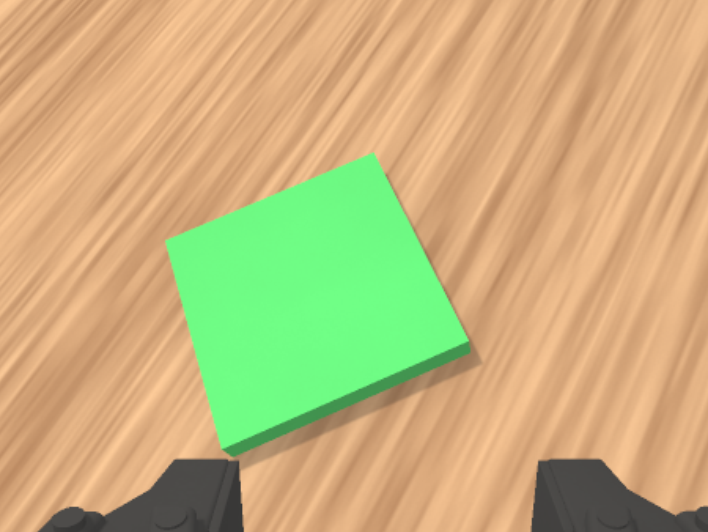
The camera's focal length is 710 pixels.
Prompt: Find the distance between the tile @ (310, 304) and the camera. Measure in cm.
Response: about 20.1 centimeters

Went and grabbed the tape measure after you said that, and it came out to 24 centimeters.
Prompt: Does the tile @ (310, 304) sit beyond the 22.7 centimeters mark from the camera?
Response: yes

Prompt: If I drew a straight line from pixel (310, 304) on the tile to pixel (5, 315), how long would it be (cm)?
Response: about 12.4 centimeters

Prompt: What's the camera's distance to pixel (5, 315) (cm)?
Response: about 27.6 centimeters

